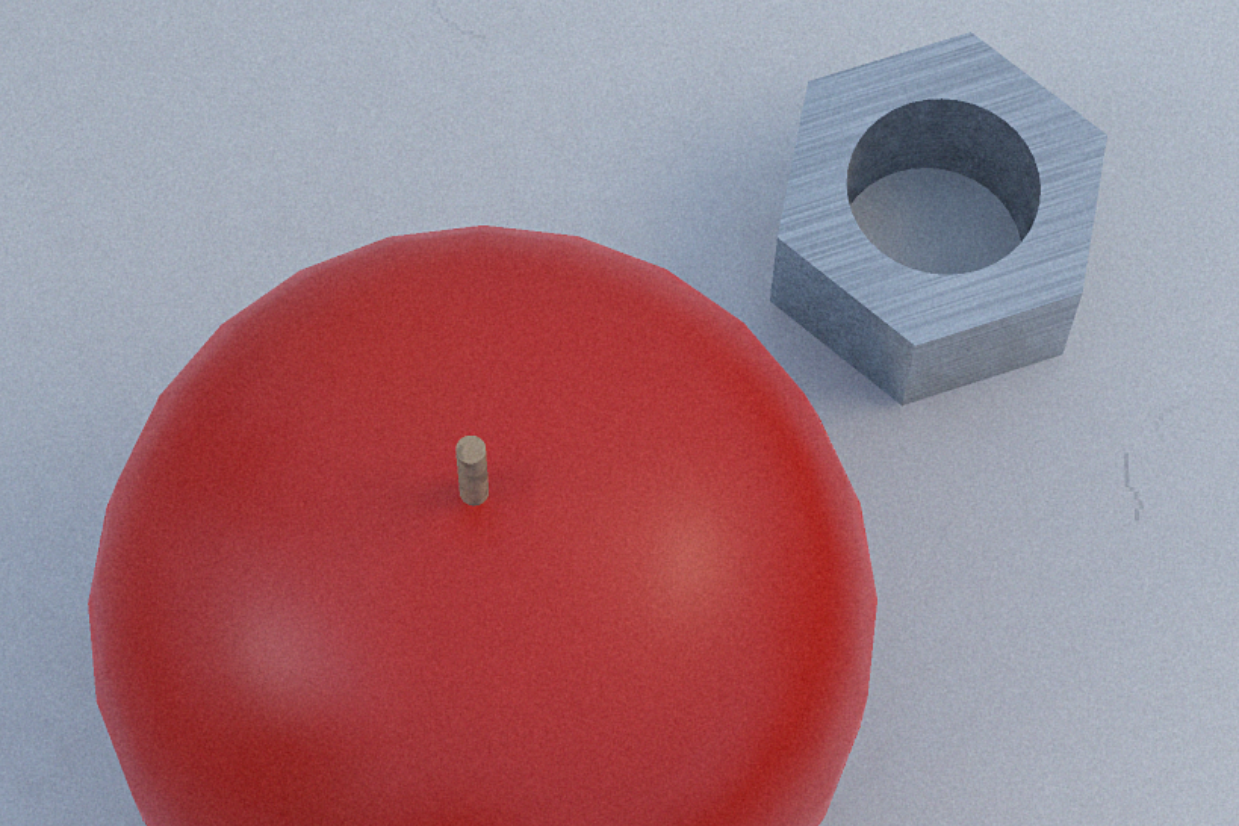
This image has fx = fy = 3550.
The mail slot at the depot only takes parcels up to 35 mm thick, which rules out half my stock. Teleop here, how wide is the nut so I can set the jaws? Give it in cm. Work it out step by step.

Depth ~ 37.0 cm
Edges: (786, 193), (1089, 244)
Span in the image = sqrt((1089 - 786)**2 + (244 - 193)**2) = 307 px
Real span = depth * span in the image / focal length = 37.0 * 307 / 3550 = 3.2 cm
